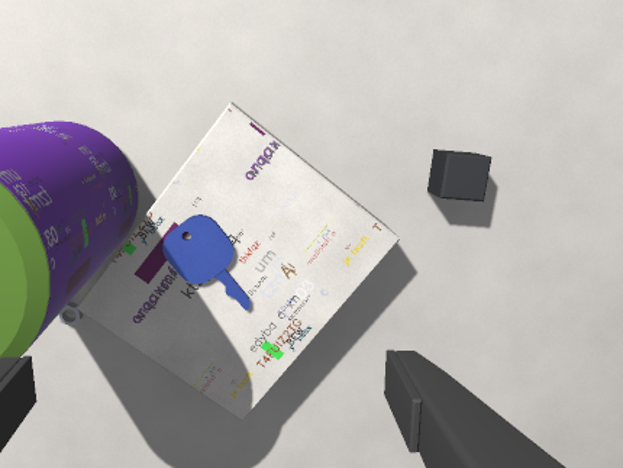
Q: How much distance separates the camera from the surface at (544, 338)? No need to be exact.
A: 11 in
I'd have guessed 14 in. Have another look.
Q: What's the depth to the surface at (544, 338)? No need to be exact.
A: 11 in
